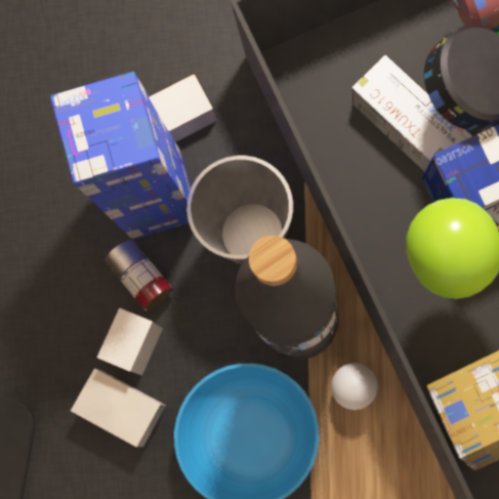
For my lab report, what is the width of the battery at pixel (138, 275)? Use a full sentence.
The battery at pixel (138, 275) measures 3.1 centimetres across.

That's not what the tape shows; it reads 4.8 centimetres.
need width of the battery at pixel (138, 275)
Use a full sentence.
The physical width of the battery at pixel (138, 275) comes out to 4.8 centimetres.

